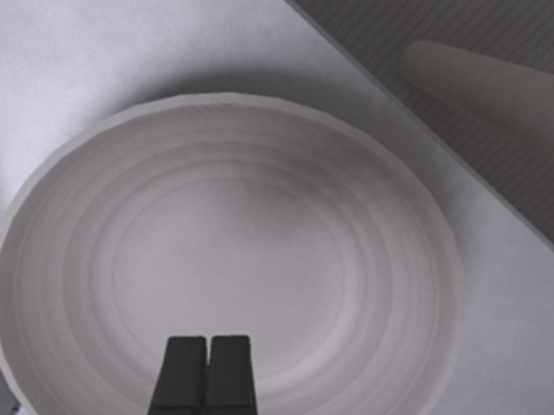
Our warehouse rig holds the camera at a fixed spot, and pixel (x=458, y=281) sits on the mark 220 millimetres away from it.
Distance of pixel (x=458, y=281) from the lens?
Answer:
220 millimetres
